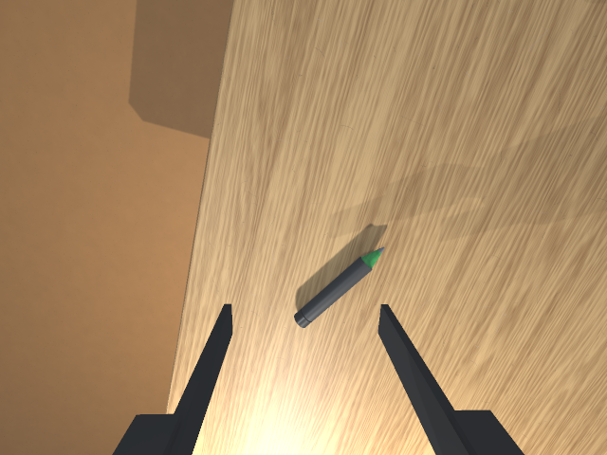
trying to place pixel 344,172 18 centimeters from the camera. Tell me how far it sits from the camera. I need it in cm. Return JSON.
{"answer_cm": 25.4}
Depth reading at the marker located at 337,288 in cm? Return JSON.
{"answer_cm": 26.9}
